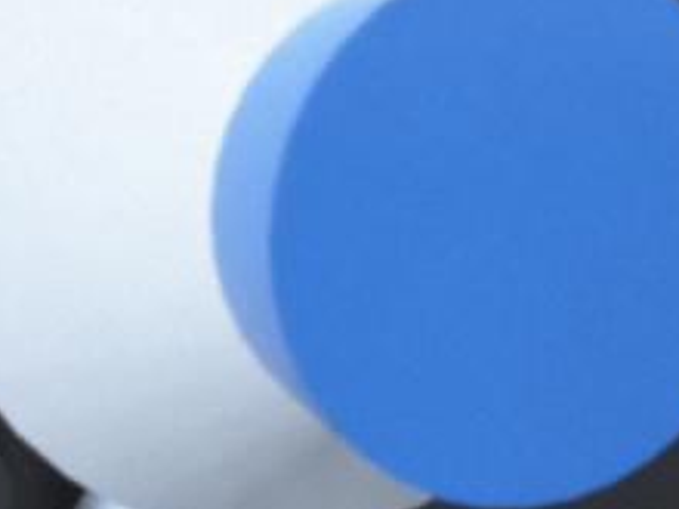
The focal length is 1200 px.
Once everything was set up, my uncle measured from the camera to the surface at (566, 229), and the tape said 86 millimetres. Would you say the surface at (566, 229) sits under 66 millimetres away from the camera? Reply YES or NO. NO
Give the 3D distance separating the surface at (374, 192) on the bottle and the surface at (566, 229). 15 millimetres
